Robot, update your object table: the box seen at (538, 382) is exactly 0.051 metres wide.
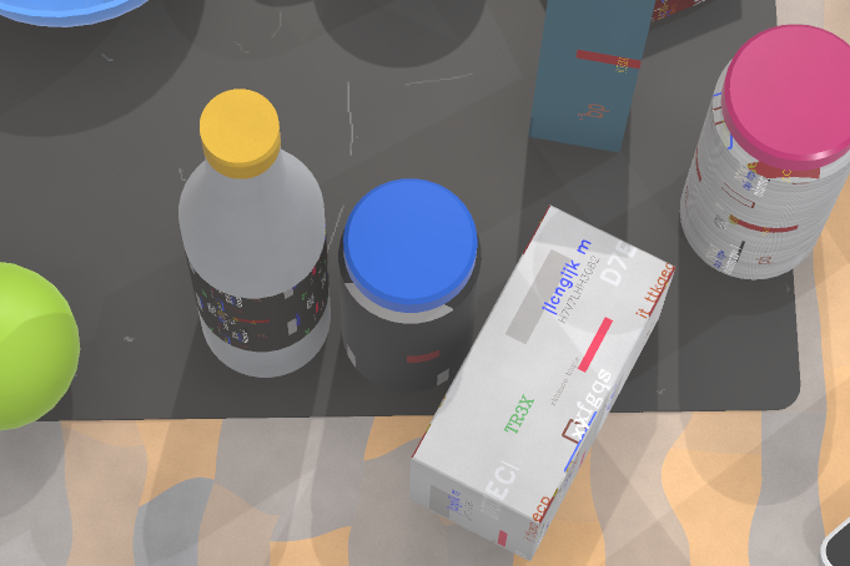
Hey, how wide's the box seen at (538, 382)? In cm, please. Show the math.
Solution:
Real size ≈ 5.1 cm (from the question)
No estimate is needed, so the answer is 5.1 cm.
